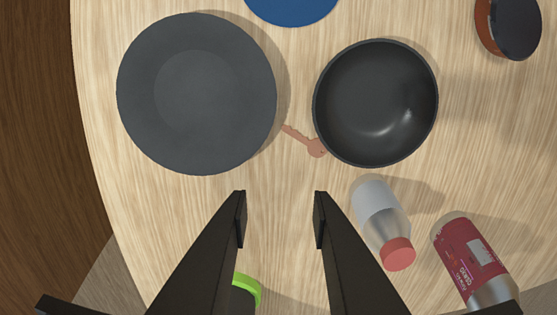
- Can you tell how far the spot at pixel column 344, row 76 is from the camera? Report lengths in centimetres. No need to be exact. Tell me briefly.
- About 25 cm.
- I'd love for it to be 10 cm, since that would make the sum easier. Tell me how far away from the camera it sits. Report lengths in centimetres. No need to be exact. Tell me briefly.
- 25 cm from the camera.
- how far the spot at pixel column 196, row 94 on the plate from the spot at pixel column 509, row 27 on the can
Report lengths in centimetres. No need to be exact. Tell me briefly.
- approx 32 cm
